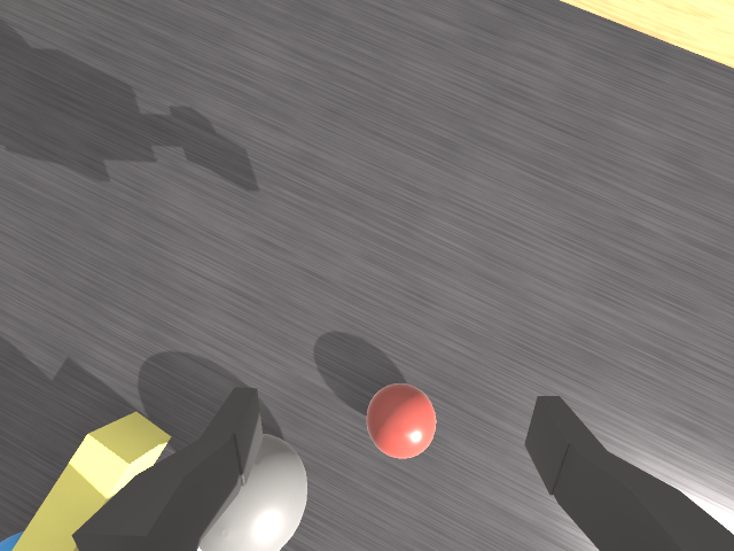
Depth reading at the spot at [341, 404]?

231 mm

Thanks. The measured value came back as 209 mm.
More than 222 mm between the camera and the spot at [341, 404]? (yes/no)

no

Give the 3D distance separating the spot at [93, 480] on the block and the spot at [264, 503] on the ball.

101 mm

